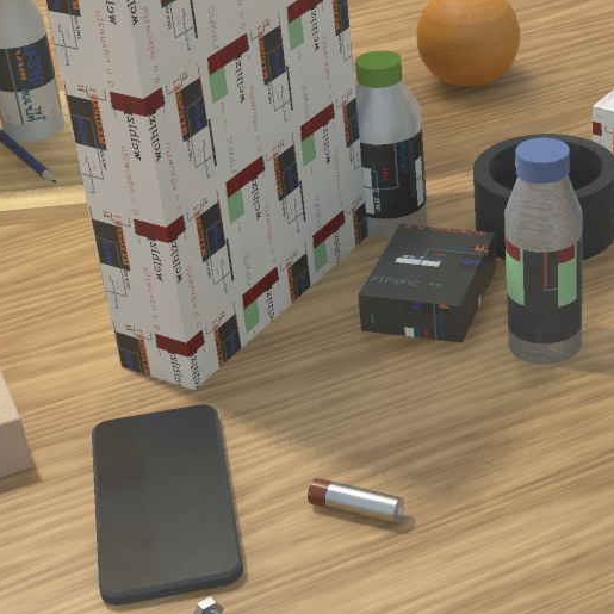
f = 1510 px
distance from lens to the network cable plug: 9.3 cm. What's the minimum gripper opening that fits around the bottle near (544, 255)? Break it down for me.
Depth ≈ 86.3 cm
Opposite edges: (506, 251), (581, 251)
Span in pixels = 581 - 506 = 75 px
Physical span = depth × span in pixels / focal length = 86.3 × 75 / 1510 = 4.3 cm
